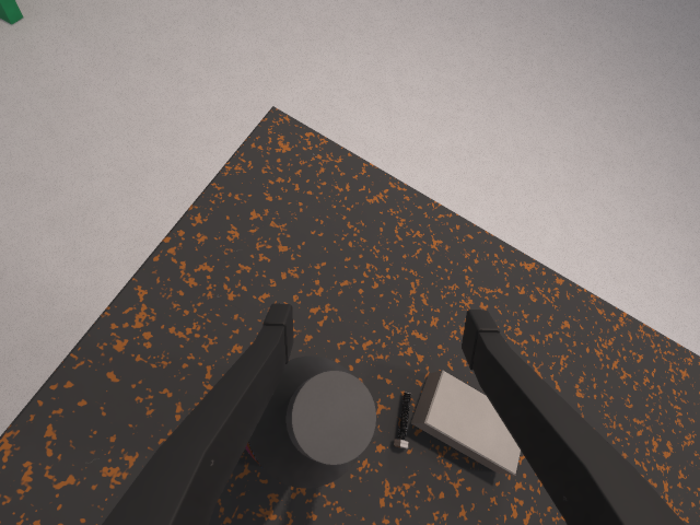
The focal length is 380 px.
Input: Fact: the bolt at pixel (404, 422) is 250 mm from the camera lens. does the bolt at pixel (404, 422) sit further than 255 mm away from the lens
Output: No
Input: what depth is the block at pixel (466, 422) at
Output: Around 247 mm
